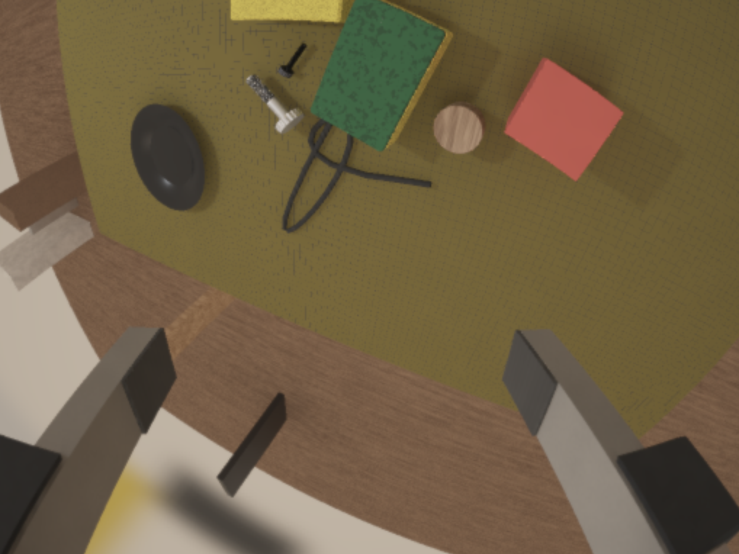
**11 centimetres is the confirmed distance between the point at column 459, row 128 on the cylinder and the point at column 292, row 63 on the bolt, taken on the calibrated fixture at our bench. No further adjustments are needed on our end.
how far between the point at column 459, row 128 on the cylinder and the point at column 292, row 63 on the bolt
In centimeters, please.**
11 cm

